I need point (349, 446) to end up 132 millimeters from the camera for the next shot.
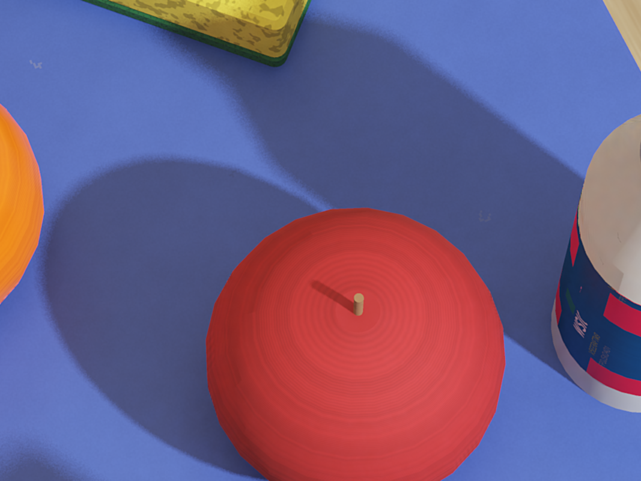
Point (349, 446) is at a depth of 742 millimeters.
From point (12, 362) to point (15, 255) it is 47 millimeters.
